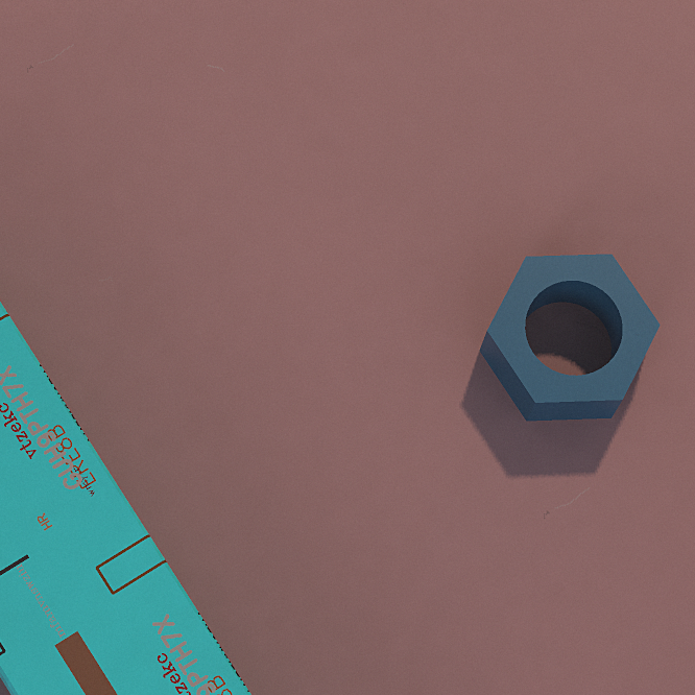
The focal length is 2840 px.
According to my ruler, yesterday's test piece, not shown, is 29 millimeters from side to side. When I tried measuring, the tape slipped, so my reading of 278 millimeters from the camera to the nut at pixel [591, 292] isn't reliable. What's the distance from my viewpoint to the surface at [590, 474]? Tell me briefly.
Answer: Around 730 millimeters.
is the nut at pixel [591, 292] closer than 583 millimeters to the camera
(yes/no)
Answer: no
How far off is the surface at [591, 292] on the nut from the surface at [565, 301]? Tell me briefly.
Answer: Somewhere around 14 millimeters.
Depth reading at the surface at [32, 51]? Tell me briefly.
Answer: Roughly 751 millimeters.
